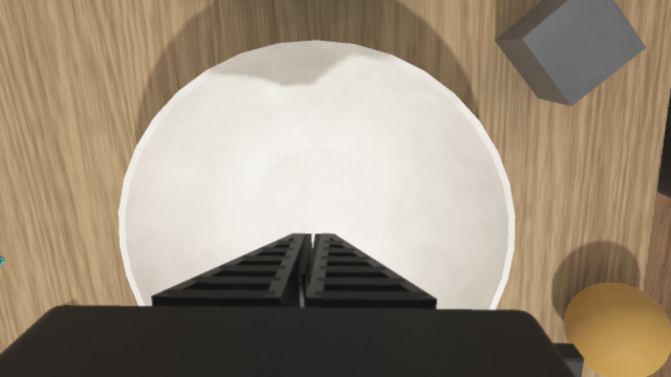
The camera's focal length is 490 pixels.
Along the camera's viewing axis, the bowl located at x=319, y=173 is 27cm out.
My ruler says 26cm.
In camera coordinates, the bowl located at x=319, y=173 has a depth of 26cm.
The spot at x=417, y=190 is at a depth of 26cm.
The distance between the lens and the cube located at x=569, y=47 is 21cm.
